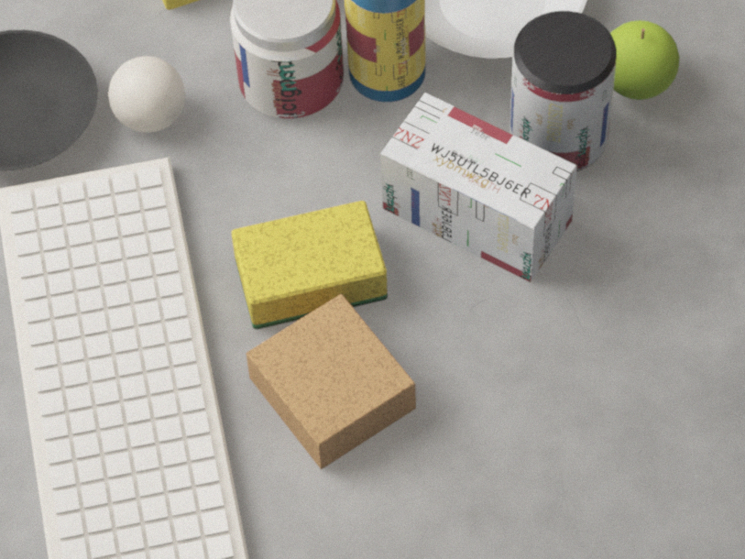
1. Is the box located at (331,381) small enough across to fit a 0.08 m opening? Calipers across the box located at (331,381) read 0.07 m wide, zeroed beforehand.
yes
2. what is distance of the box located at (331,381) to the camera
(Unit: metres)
1.28 m.
